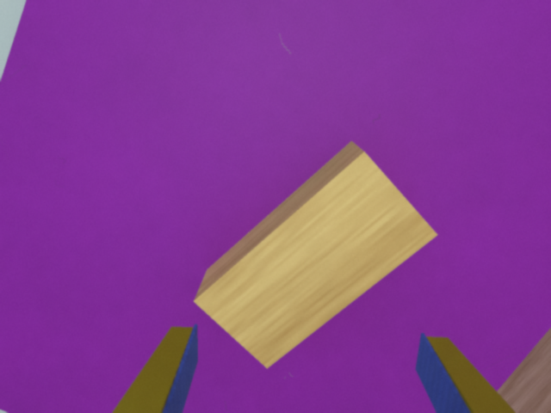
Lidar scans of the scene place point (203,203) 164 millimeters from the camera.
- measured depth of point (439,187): 160 millimeters.
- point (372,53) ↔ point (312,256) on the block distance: 76 millimeters.
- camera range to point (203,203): 164 millimeters.
